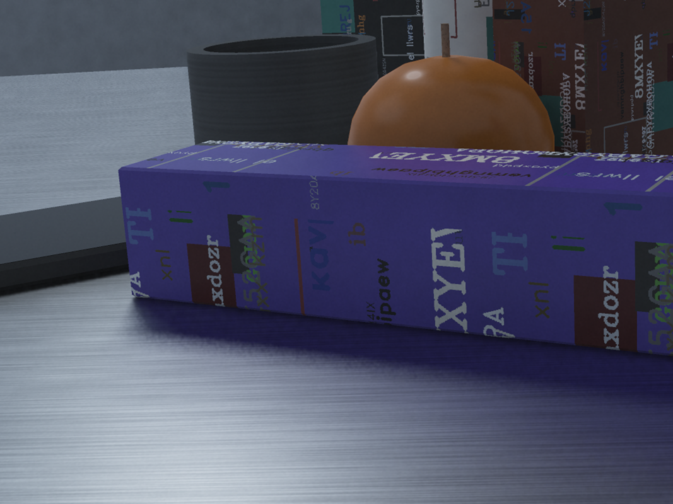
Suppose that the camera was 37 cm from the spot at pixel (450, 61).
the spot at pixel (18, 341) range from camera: 32.3 cm
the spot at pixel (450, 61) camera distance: 37 cm
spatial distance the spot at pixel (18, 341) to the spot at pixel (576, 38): 18.9 cm
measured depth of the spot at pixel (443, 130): 35.3 cm
